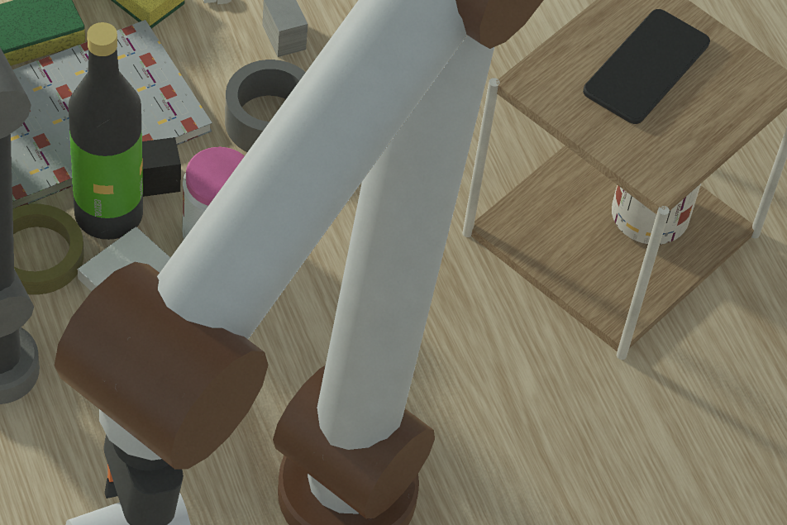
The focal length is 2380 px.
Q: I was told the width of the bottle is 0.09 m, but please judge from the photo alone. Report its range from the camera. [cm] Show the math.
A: True size ≈ 7.5 cm
Endpoints: (70, 132), (142, 129)
Size in the image = √((142 - 70)² + (132 - 129)²) = 72 px
Depth = focal length · true size / size in the image = 2380 · 7.5 / 72 = 247.9 cm
